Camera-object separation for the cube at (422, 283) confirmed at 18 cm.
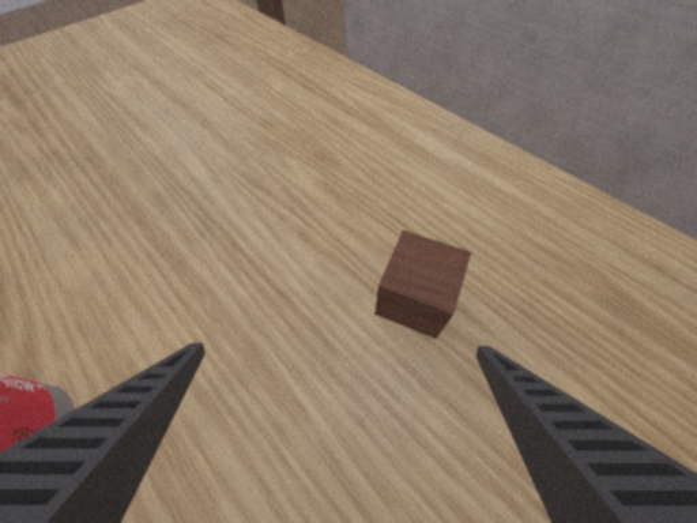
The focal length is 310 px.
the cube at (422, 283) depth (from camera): 18 cm
